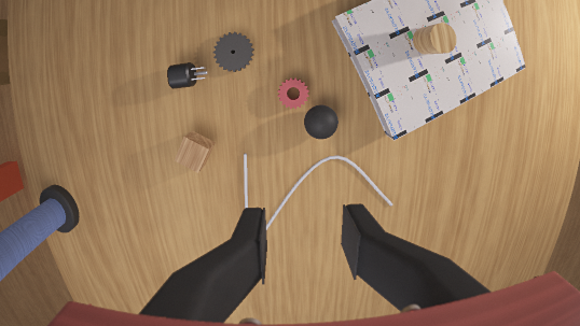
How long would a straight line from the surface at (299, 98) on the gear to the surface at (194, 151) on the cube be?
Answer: 14.6 centimetres
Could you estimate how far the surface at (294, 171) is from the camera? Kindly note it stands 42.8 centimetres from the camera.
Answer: 42.8 centimetres
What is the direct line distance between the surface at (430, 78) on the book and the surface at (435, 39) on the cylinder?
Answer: 7.3 centimetres
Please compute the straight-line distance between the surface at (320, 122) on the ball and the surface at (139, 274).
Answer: 44.2 centimetres
